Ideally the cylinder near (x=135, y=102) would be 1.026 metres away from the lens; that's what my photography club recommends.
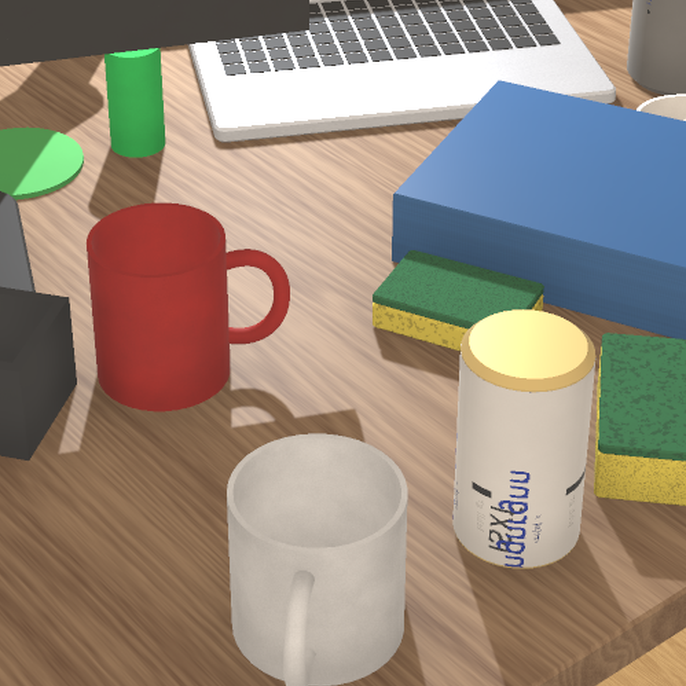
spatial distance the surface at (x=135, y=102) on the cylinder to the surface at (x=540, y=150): 0.288 metres
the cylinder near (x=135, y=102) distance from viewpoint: 1.271 metres
